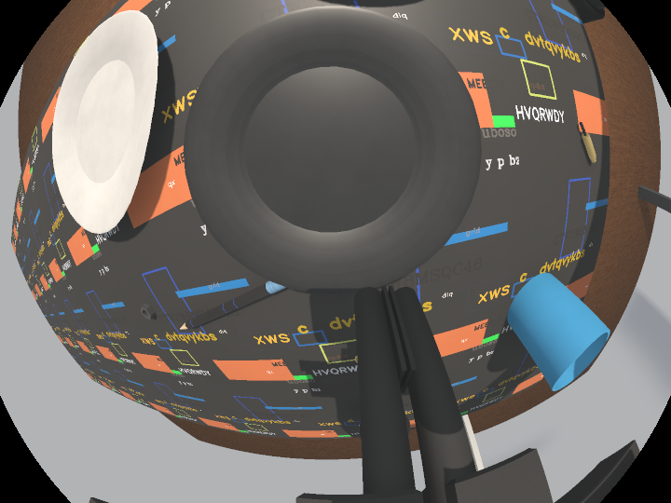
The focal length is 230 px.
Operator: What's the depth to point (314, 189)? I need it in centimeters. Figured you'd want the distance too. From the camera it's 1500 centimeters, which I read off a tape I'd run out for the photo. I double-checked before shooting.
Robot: That 1500 centimeters doesn't fit this picture. I'd estimate 13.5 centimeters.
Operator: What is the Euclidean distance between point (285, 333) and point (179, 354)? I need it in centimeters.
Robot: Close to 17.5 centimeters.
